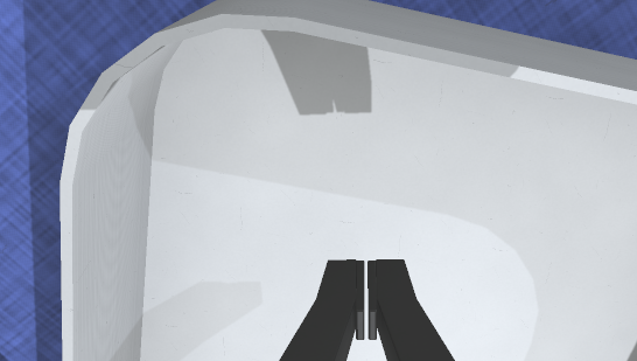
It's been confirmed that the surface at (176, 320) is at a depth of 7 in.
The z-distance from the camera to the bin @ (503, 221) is 6 in.
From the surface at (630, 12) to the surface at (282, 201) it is 4 in.
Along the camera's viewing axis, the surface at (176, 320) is 7 in out.
